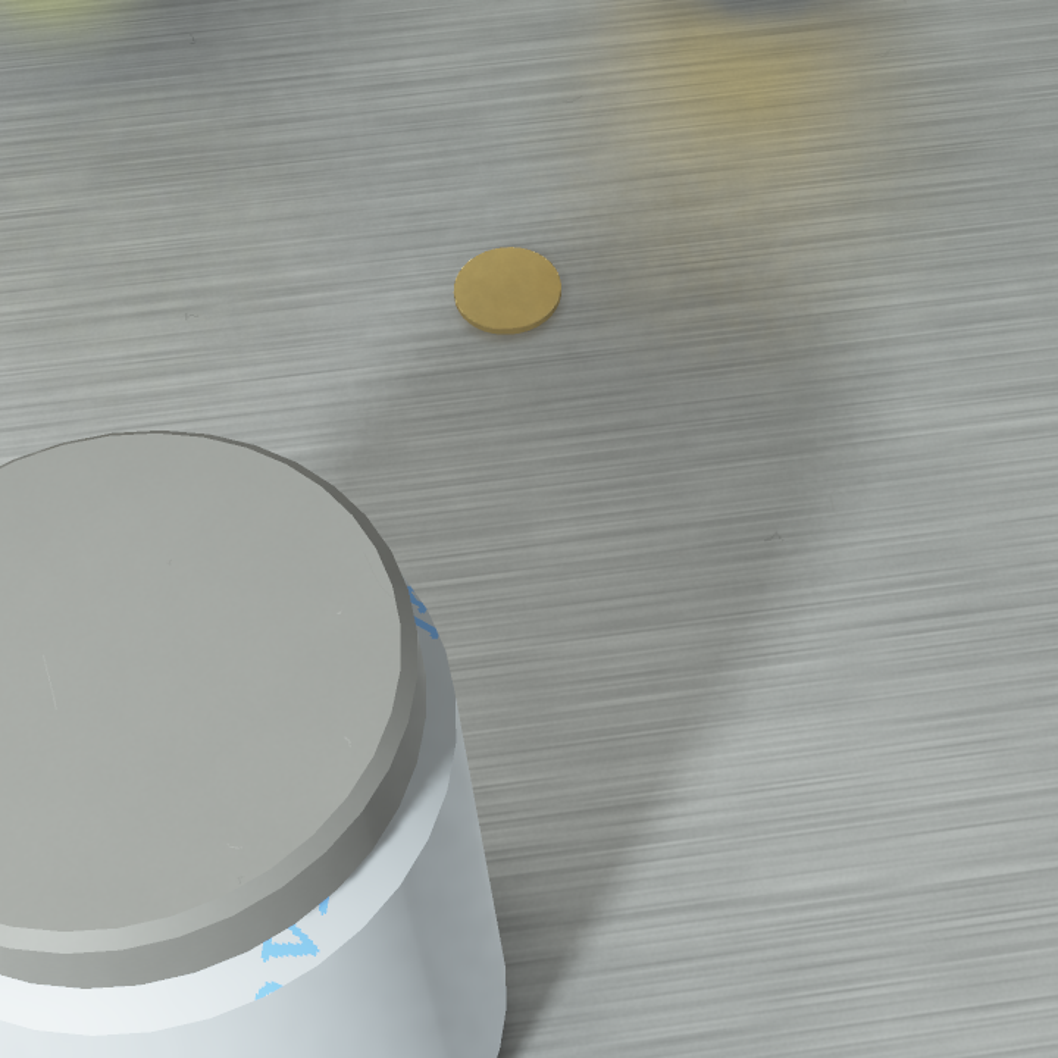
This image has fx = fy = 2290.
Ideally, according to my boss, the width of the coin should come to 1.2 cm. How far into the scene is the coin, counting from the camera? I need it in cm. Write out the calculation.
Physical span ≈ 2.3 cm
Endpoints: (454, 290), (560, 290)
Apparent span = 560 - 454 = 106 px
Distance = focal length × physical span / apparent span = 2290 × 2.3 / 106 = 49.7 cm
